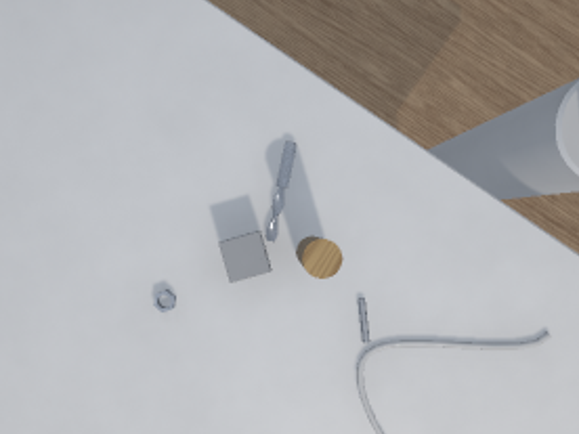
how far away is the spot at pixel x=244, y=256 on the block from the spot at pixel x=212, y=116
Looks like 11.9 cm.
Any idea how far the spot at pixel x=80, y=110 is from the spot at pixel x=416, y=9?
I'd say 101.6 cm.
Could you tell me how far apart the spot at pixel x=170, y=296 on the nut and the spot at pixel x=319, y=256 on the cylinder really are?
14 cm
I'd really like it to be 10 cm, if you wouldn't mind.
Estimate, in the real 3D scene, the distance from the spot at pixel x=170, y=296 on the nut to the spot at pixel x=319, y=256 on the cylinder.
Estimated: 14 cm.
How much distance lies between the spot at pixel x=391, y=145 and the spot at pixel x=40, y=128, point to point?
They're about 28.4 cm apart.
